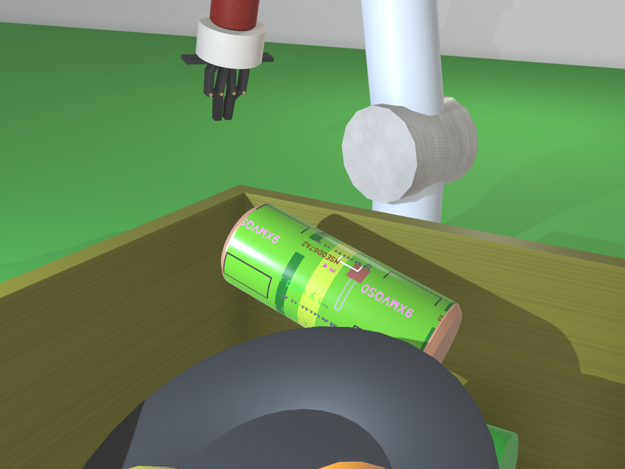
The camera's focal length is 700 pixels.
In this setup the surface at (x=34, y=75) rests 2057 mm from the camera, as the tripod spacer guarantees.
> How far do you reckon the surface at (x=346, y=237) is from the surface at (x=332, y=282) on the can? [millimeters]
I get 83 mm.
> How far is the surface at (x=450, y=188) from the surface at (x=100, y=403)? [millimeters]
I get 787 mm.
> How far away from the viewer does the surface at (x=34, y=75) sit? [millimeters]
Depth: 2057 mm.
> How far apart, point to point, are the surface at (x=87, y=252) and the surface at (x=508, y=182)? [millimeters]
Straight line: 870 mm.
